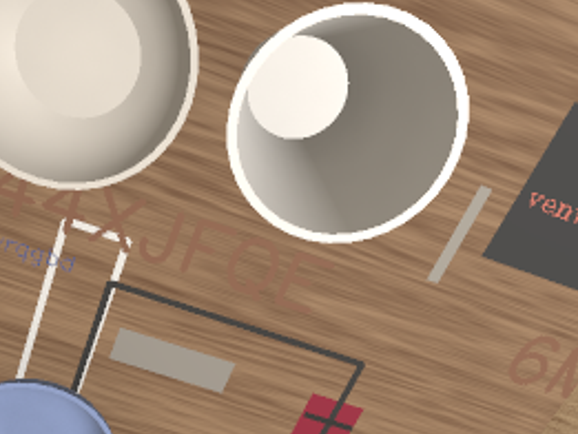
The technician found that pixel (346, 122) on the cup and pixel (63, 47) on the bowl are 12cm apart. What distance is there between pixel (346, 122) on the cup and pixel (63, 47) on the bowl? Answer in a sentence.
It comes to 12cm.
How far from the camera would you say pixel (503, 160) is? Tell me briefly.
29.2cm.
